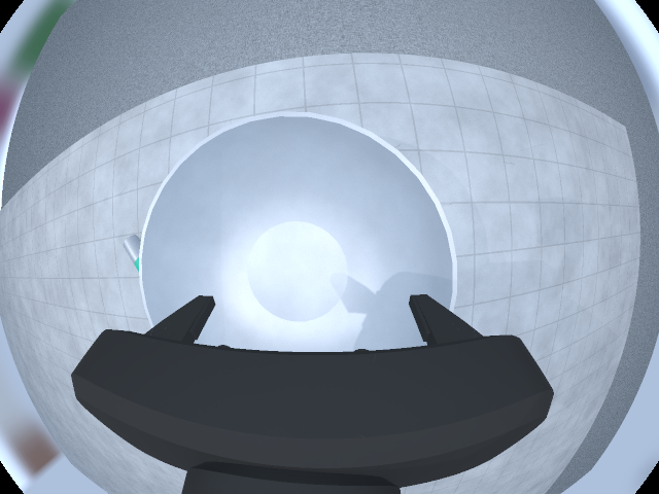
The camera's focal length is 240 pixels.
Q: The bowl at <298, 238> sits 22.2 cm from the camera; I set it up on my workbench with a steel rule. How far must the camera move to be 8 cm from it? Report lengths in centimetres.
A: 14.2
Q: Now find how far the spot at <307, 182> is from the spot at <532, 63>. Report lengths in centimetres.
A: 215.1
